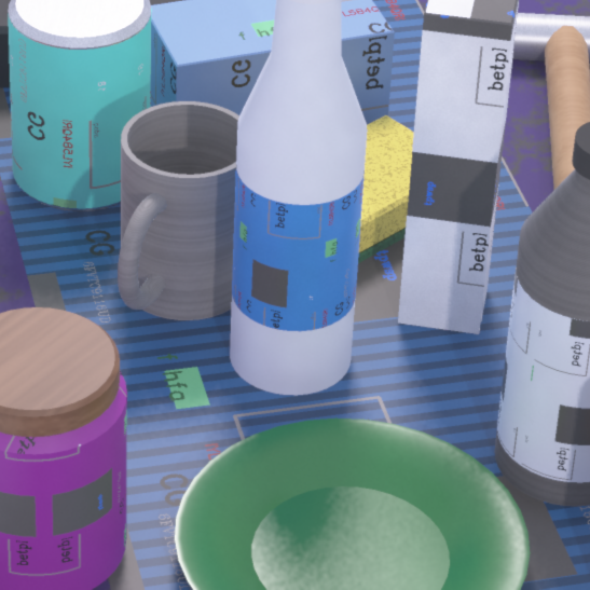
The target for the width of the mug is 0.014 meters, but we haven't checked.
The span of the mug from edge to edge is 0.057 meters.
